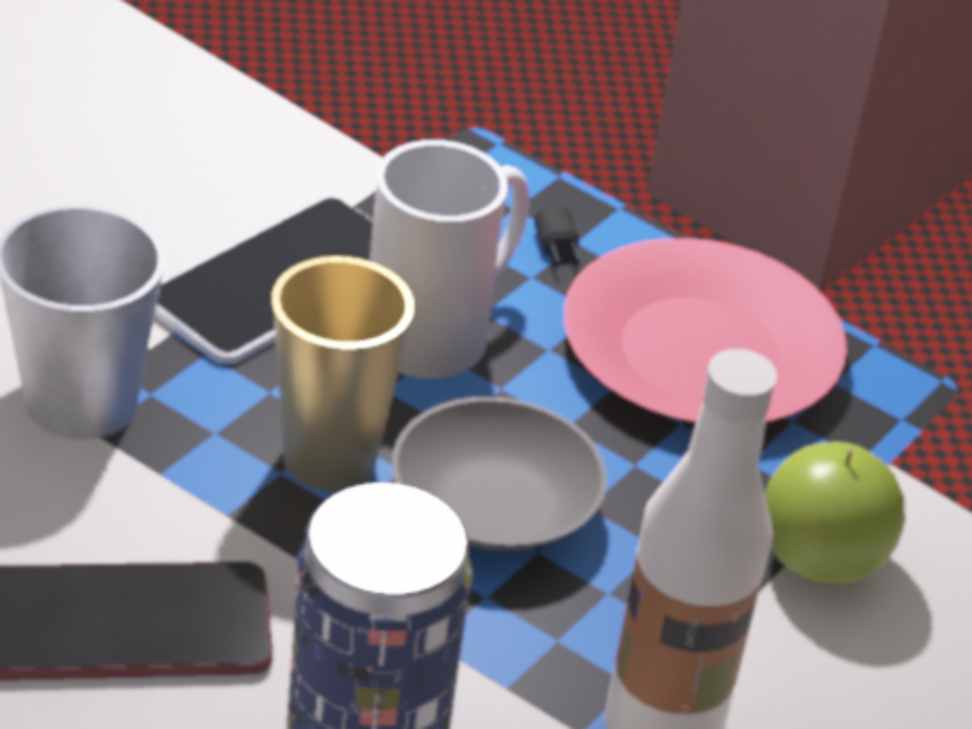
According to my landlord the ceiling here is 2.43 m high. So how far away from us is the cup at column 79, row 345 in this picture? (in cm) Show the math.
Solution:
True size ~ 7.1 cm
Endpoints: (9, 321), (152, 321)
Size in pixels = 152 - 9 = 143 px
Focal length ~ 2710 px
Distance from the camera = focal length * true size / size in pixels = 2710 * 7.1 / 143 = 134.6 cm
